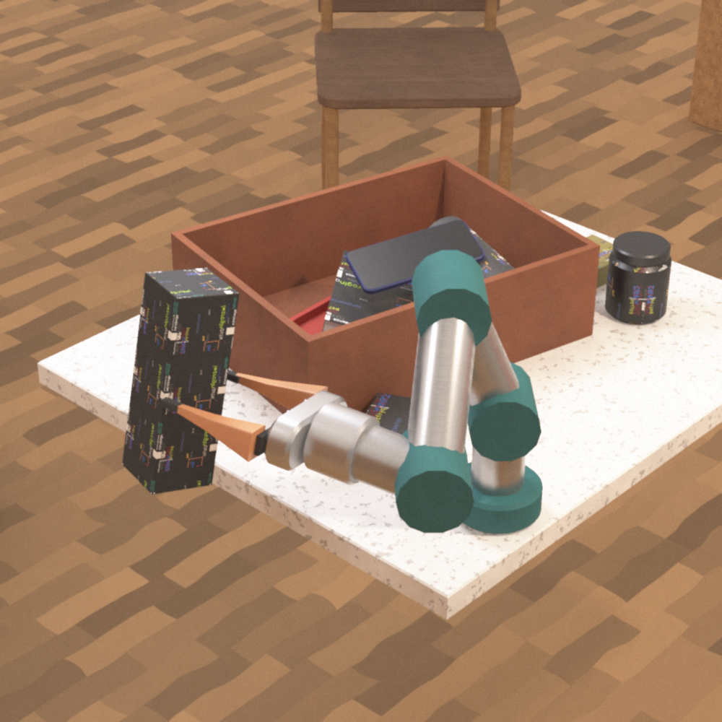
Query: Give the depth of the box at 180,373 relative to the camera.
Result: 165 cm
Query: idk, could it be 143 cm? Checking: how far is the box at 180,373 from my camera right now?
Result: 165 cm
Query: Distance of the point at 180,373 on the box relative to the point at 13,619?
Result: 142 cm
